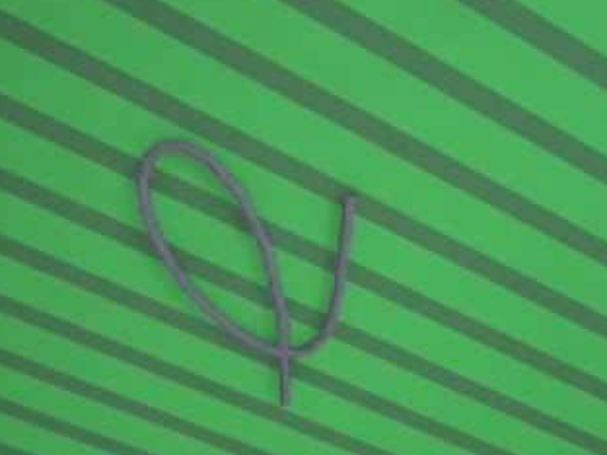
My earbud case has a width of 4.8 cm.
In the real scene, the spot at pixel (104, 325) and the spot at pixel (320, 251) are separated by 14 cm, point to point.
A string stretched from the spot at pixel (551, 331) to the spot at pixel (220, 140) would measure 23 cm.
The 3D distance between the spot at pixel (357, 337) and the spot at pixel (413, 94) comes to 14 cm.
